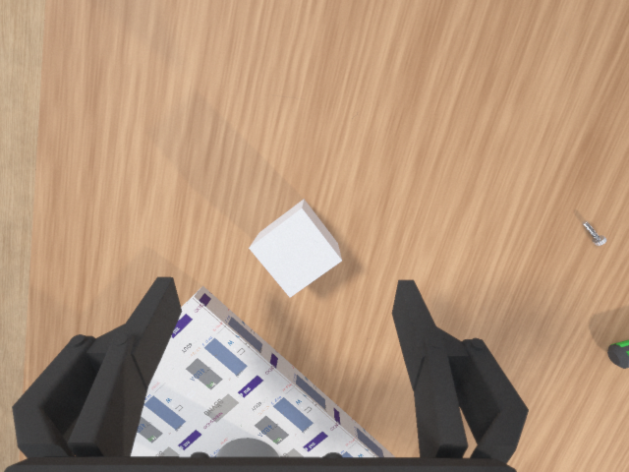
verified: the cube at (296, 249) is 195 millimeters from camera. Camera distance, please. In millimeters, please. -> Depth: 195 millimeters.
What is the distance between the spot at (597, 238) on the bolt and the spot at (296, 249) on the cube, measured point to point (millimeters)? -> 199 millimeters
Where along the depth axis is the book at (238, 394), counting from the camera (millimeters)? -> It's 239 millimeters away.
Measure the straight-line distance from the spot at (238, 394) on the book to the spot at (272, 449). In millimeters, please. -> It comes to 50 millimeters.
